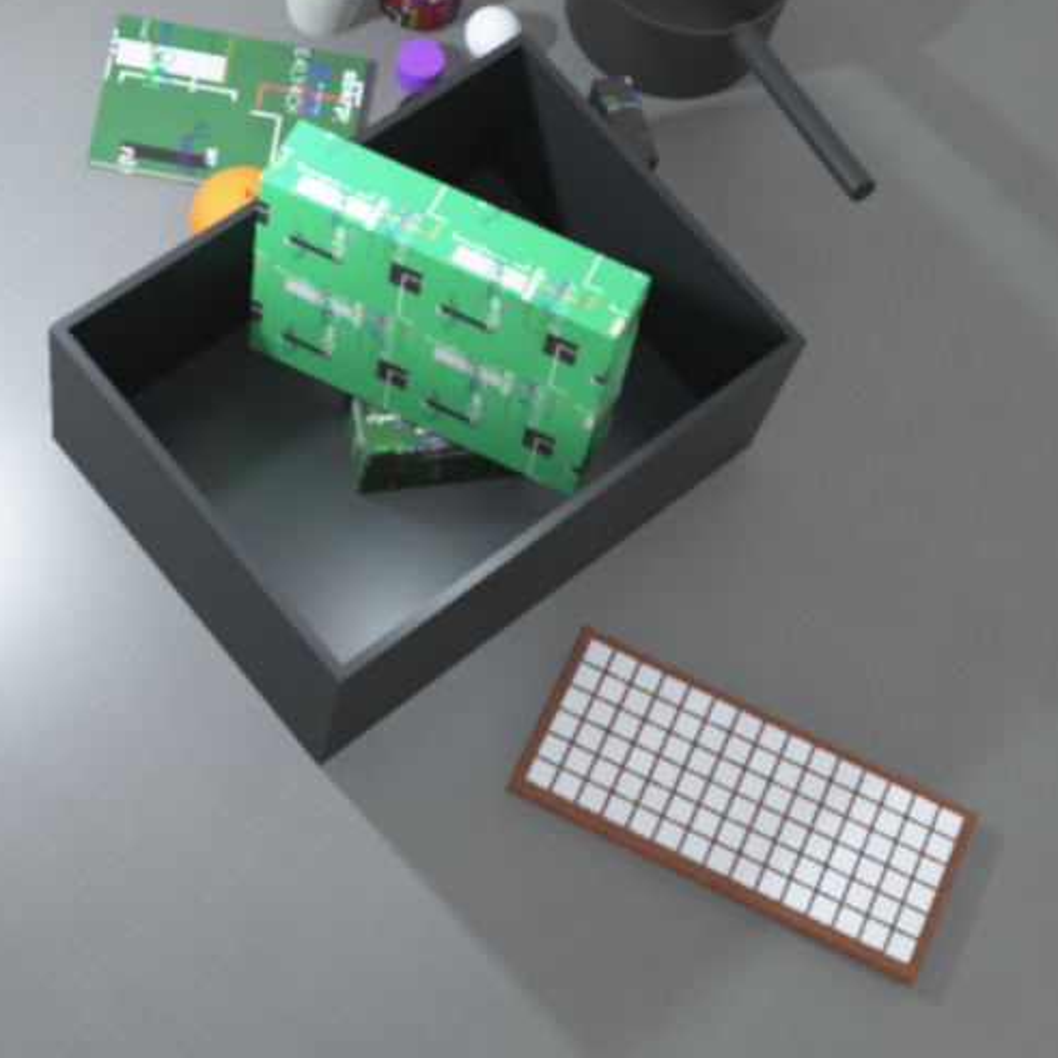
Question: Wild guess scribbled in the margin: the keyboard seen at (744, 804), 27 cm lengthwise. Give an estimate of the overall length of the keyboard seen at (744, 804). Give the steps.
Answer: Distance ≈ 173.2 cm
Endpoints: (546, 708), (944, 900)
Size in pixels = √((944 - 546)² + (900 - 708)²) = 442 px
Focal length ≈ 2550 px
Physical size = distance · size in pixels / focal length = 173.2 · 442 / 2550 = 30.0 cm
